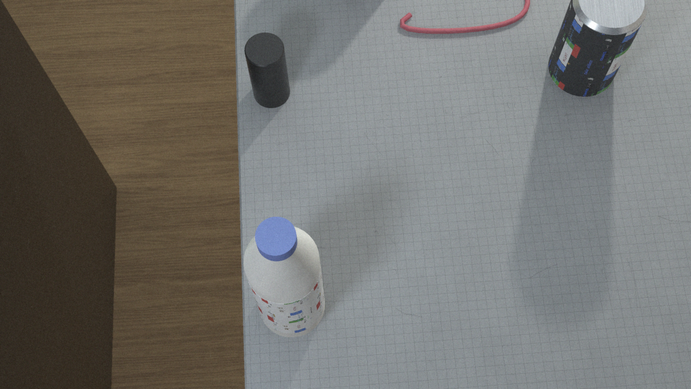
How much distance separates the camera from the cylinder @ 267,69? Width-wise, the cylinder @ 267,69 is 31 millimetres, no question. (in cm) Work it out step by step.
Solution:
Actual size = 3.1 cm, as given
Opposite edges: (249, 73), (286, 67)
Apparent size = √((286 - 249)² + (73 - 67)²) = 37 px
Focal length ≈ 920 px
Depth = focal length × actual size / apparent size = 920 × 3.1 / 37 = 77.1 cm
